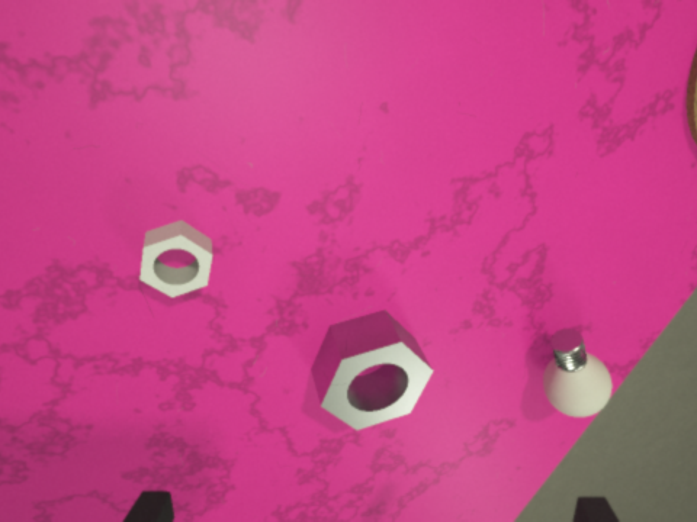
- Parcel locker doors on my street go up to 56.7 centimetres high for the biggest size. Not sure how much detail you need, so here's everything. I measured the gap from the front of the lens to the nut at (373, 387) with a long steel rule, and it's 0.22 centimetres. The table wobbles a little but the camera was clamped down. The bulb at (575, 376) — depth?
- 22.4 centimetres
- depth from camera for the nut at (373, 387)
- That 0.22 centimetres doesn't fit this picture. I'd estimate 21.6 centimetres.
